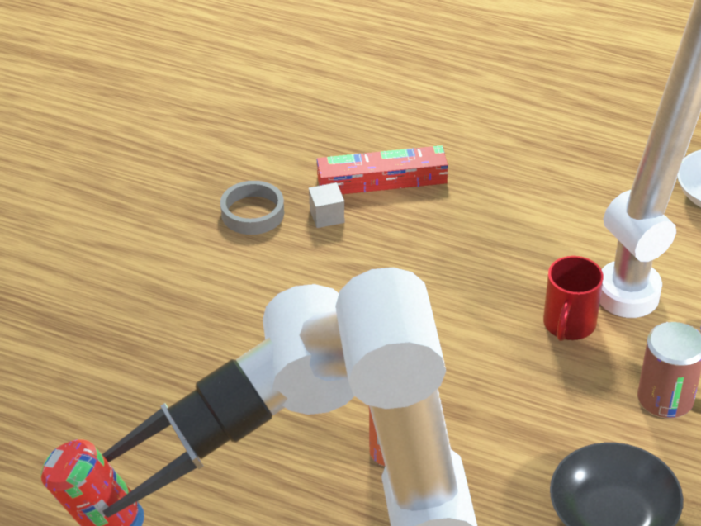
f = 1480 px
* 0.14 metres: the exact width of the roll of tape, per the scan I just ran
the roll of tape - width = 0.14 metres.
